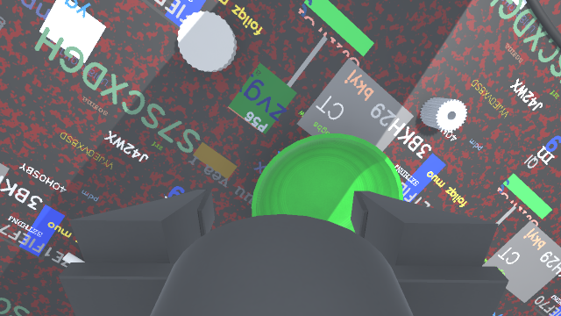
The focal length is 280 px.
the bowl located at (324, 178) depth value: 0.222 m
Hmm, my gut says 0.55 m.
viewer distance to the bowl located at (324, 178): 0.222 m
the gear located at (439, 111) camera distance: 0.195 m
